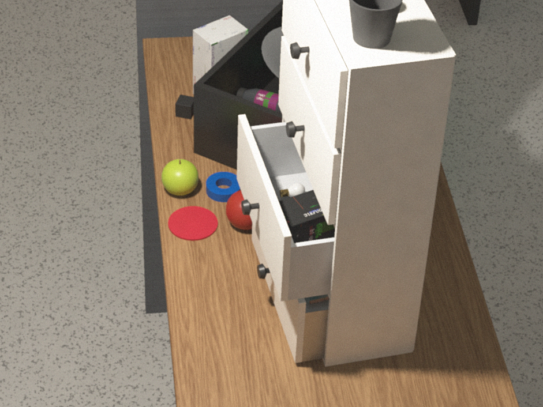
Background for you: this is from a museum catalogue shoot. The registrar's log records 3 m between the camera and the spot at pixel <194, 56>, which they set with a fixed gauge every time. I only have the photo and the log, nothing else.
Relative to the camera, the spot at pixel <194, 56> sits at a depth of 3 m.
